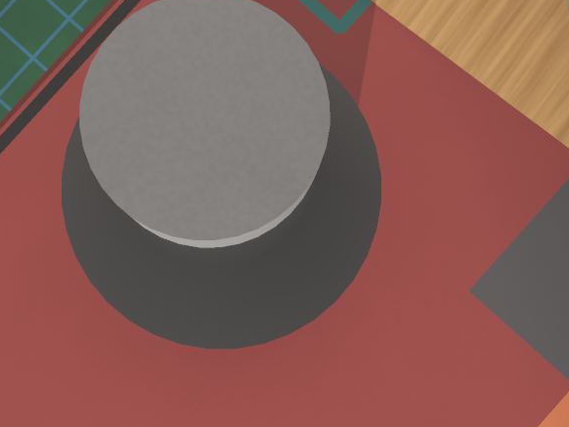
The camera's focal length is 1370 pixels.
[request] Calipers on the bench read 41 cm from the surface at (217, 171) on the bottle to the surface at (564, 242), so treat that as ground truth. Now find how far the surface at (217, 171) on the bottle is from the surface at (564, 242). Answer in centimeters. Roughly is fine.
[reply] 41 cm
